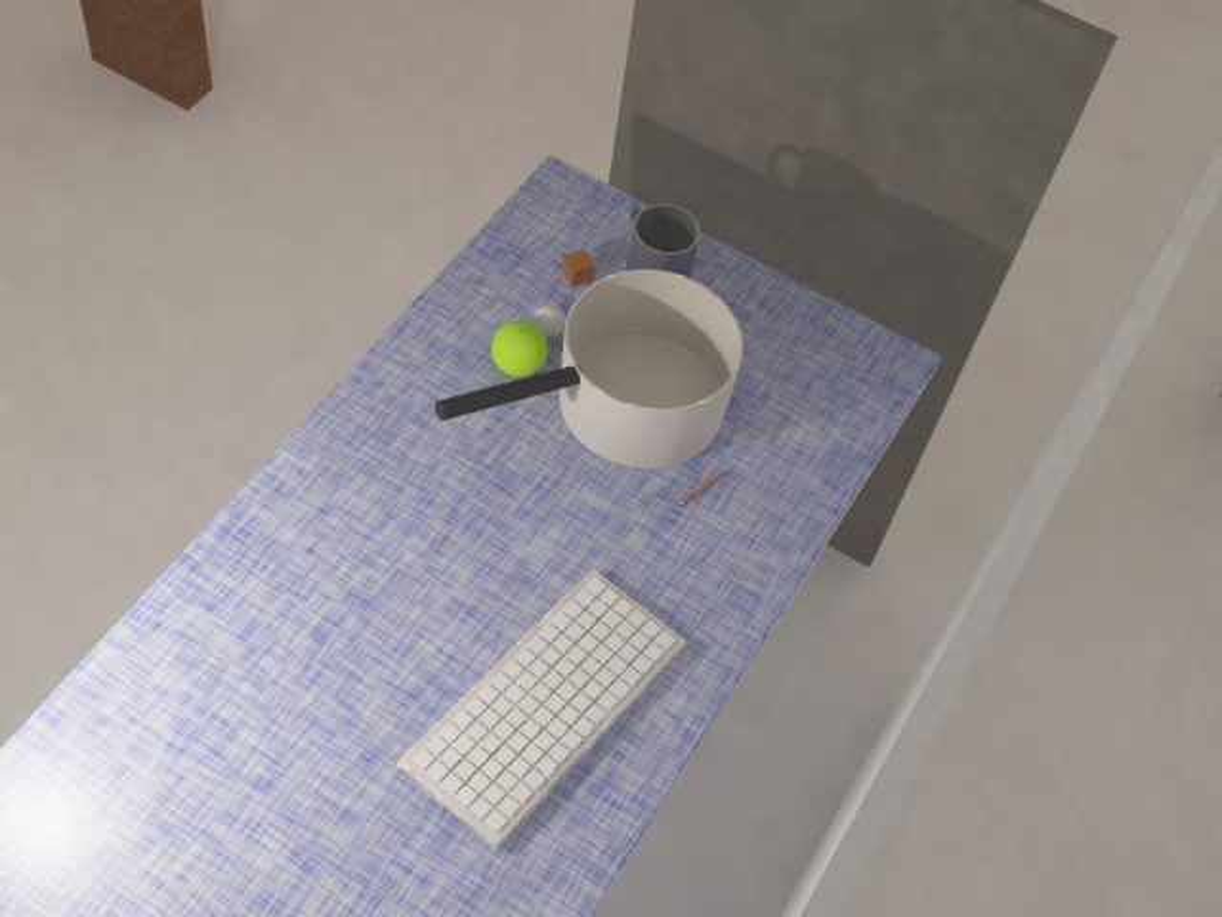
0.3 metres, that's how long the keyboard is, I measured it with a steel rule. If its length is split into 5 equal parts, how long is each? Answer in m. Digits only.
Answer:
0.06
